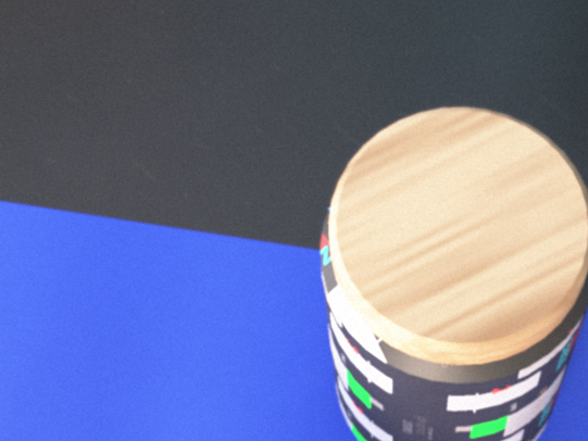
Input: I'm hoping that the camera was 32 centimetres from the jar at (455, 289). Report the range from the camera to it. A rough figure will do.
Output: I'd estimate 43 centimetres.
